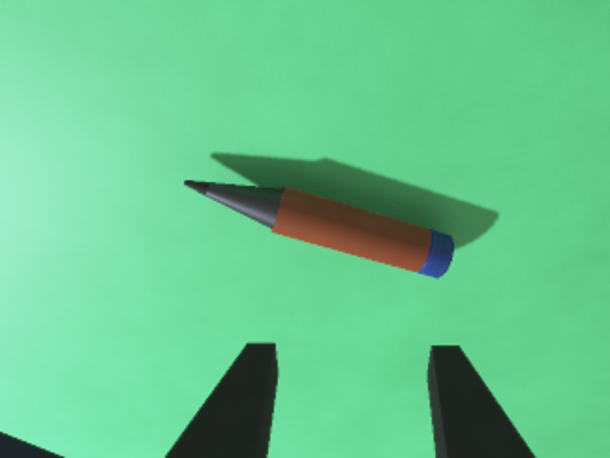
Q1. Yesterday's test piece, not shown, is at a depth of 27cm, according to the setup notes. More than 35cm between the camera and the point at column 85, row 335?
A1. nope

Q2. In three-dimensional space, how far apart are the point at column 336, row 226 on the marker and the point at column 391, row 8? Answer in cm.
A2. About 7.5cm apart.

